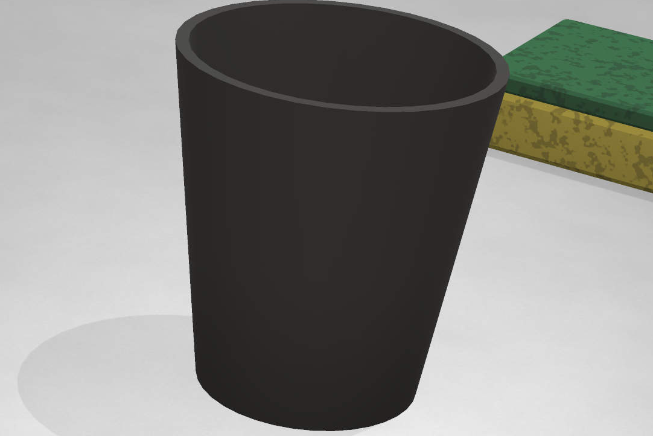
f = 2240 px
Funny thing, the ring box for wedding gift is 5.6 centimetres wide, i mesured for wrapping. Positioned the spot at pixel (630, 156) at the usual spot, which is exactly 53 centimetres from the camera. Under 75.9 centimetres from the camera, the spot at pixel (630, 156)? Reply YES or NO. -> YES
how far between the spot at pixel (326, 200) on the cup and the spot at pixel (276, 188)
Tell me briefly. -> I get 0.9 centimetres.
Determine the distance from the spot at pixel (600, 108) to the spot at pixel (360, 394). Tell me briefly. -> Straight line: 15.1 centimetres.
